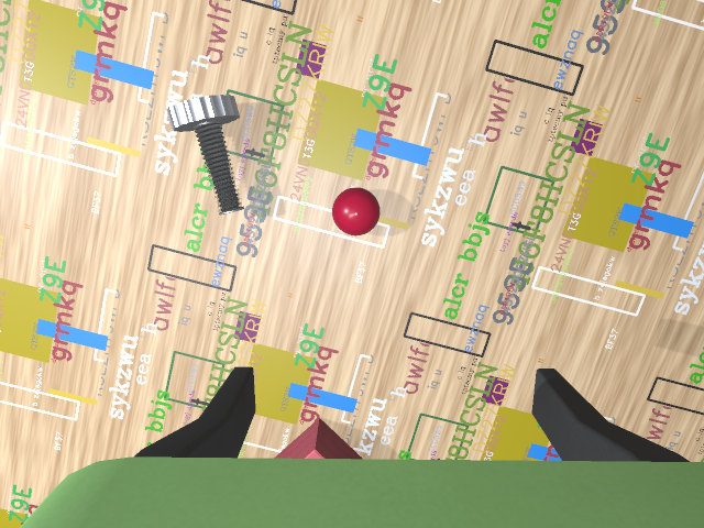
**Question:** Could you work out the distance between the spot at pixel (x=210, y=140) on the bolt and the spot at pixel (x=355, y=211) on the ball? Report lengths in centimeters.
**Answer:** Close to 9.1 cm.

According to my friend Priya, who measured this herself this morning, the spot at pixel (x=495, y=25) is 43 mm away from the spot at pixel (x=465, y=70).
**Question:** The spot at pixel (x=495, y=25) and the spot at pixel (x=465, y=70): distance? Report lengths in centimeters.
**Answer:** Straight line: 4.3 cm.

